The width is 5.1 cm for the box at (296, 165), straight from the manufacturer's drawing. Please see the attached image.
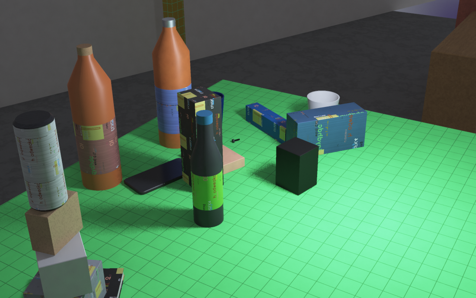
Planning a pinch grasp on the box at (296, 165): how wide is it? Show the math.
Physical span ≈ 5.1 cm (given)
There's nothing to calculate: the width is 5.1 cm.
